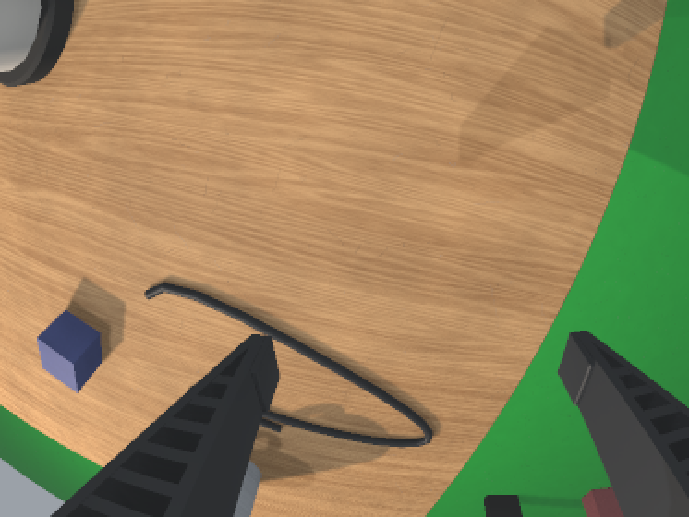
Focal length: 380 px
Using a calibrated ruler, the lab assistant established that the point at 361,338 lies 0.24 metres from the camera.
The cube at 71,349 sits 0.249 metres from the camera.
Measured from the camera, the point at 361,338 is 0.24 metres away.
